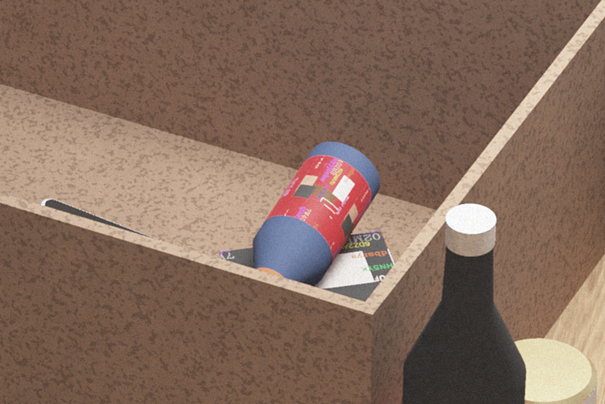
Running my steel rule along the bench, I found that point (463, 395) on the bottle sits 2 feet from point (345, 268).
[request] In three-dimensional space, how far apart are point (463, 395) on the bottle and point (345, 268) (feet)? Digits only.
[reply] 2
